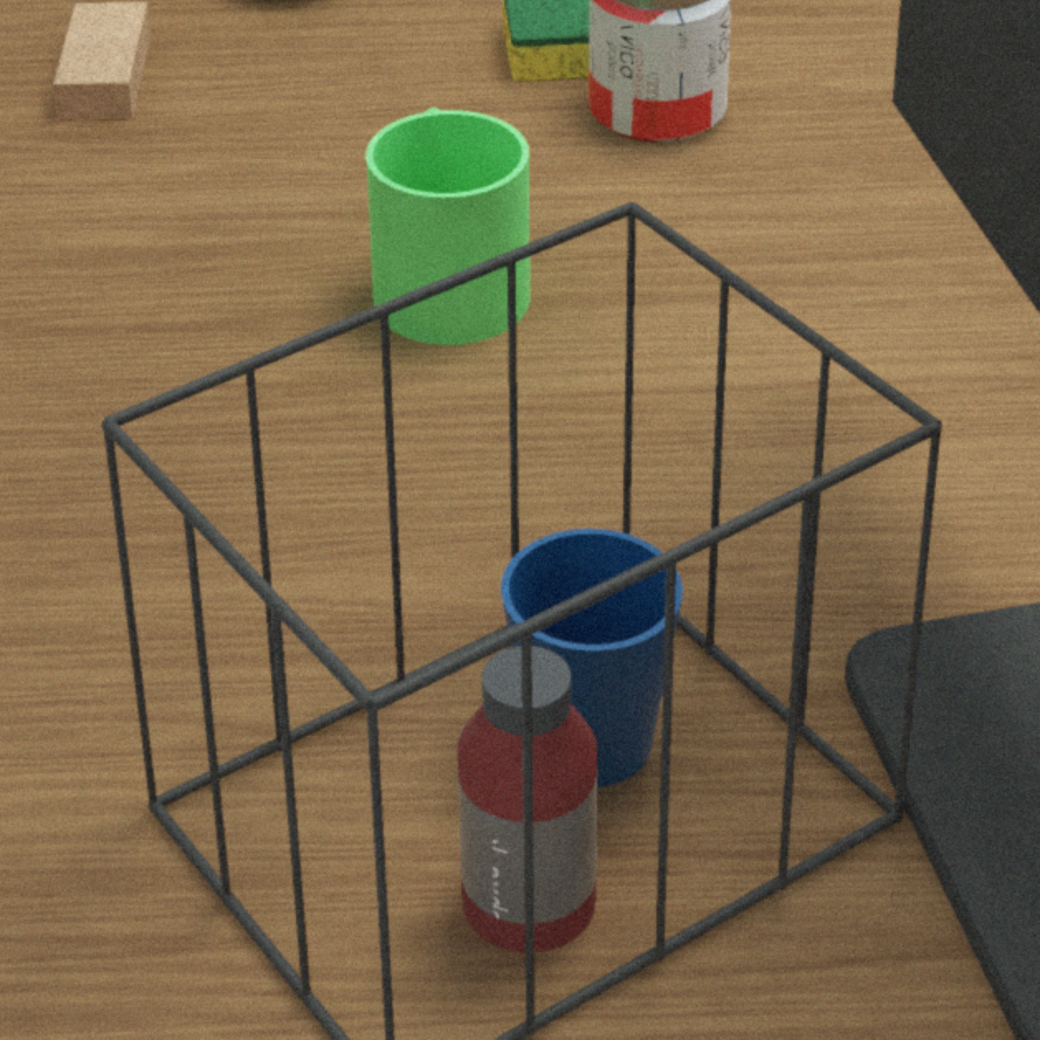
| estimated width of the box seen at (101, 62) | 46 mm |
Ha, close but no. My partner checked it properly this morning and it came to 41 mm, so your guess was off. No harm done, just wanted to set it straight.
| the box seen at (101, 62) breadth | 41 mm |
